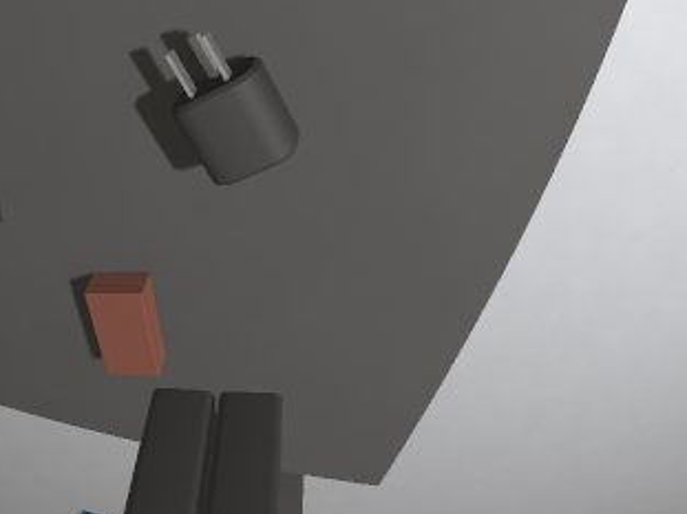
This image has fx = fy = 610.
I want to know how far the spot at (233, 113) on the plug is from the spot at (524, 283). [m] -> 0.959 m
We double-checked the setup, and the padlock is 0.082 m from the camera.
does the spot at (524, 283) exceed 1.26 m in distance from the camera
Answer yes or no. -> no
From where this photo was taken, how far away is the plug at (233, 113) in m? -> 0.178 m
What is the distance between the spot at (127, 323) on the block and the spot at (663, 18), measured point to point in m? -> 0.891 m
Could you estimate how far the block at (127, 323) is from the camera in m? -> 0.24 m
